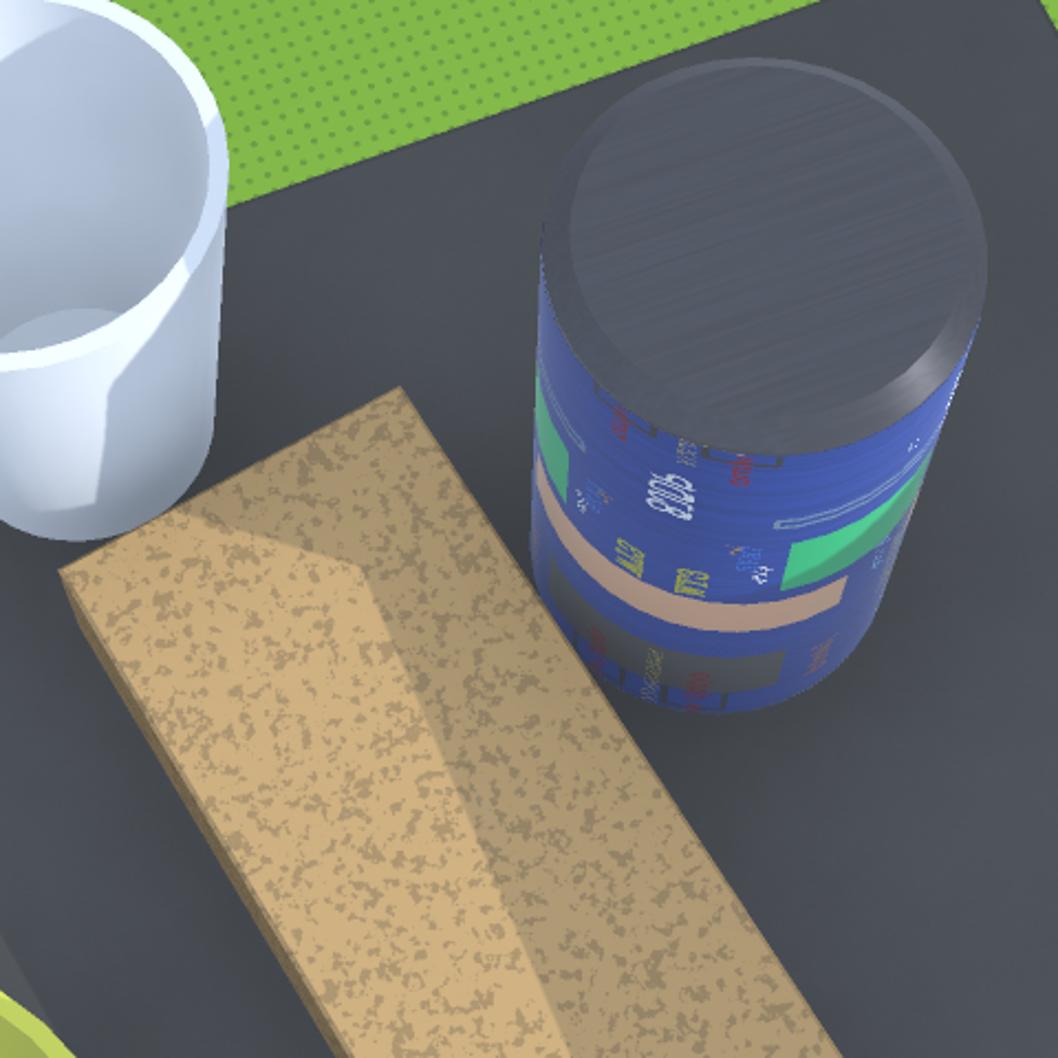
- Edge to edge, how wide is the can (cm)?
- 6.5 centimetres
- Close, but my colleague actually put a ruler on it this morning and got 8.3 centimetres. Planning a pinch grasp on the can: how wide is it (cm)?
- 8.3 centimetres
